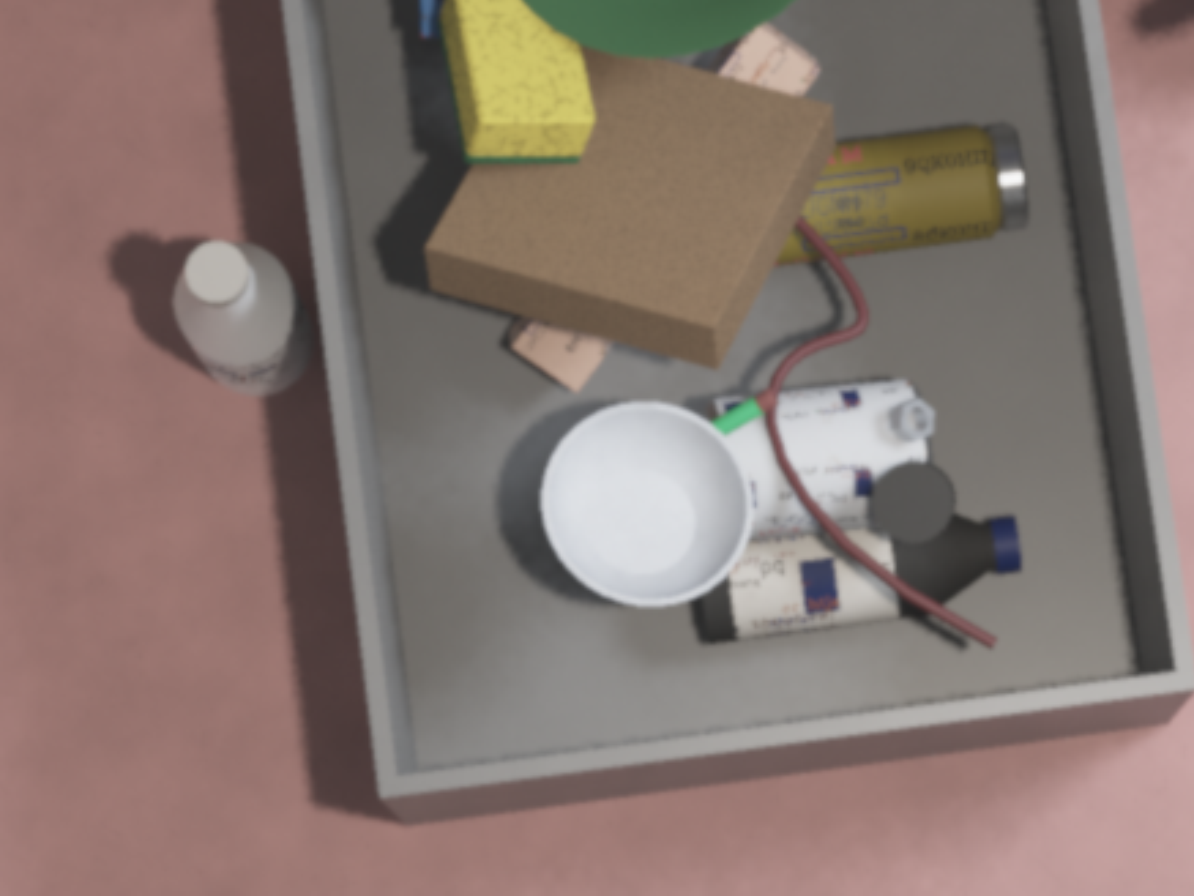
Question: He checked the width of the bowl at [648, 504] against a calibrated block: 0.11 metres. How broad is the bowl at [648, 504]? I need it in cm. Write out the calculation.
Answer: Real size ≈ 11.0 cm (from the question)
There's nothing to calculate: the width is 11.0 cm.
